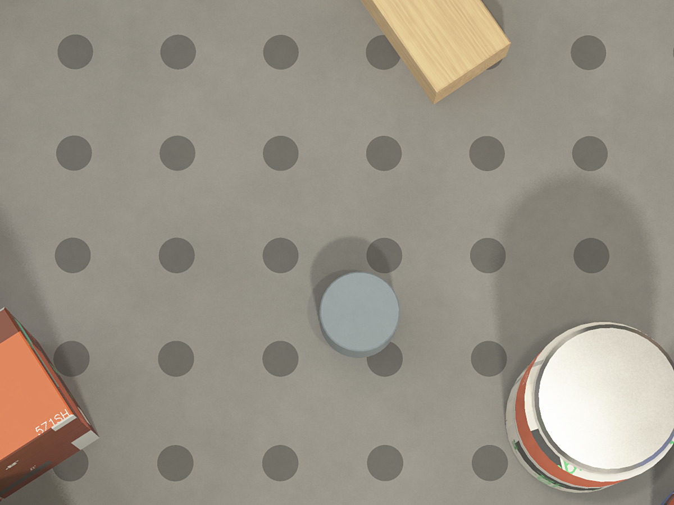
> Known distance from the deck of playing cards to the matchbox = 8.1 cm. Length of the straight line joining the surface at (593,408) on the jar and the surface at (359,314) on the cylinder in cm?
16
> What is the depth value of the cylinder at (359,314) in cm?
136
